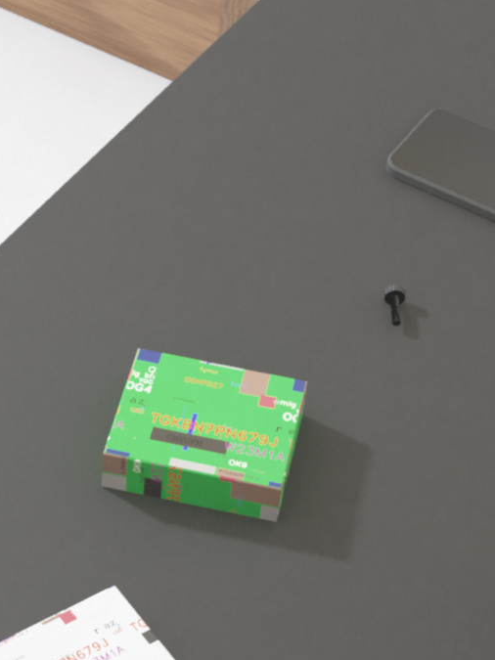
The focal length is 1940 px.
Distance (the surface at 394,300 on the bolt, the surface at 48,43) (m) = 1.586
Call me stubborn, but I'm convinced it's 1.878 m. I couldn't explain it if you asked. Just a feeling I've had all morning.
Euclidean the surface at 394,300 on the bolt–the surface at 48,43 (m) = 1.586
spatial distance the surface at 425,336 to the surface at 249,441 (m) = 0.148
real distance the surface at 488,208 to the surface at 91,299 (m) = 0.242
